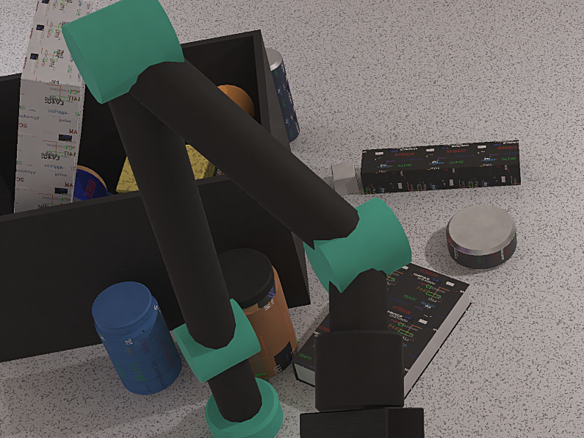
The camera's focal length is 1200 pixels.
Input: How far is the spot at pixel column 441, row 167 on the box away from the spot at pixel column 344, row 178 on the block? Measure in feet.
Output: 0.4 feet
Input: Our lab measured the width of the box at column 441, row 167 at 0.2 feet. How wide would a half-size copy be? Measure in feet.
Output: 0.1 feet
